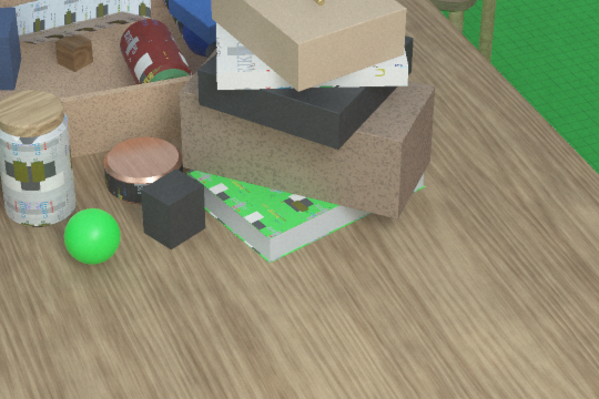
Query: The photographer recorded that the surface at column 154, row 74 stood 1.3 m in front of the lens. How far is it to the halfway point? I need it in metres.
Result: That comes to 0.65 m.
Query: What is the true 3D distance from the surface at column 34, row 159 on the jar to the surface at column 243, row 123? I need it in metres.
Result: 0.16 m
